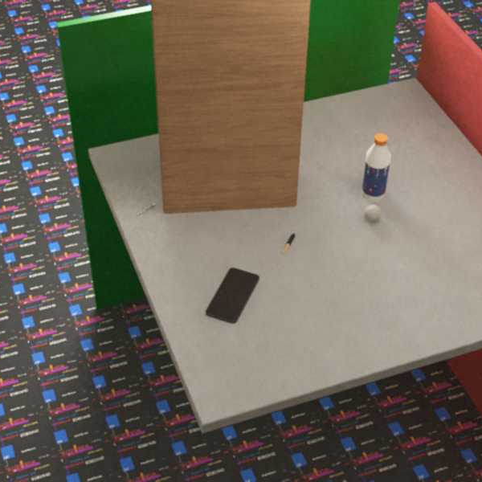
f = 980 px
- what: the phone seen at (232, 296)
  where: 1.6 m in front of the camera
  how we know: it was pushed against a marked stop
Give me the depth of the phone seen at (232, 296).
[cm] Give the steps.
Depth ~ 160.0 cm, as given
No estimate is needed, so the answer is 160.0 cm.
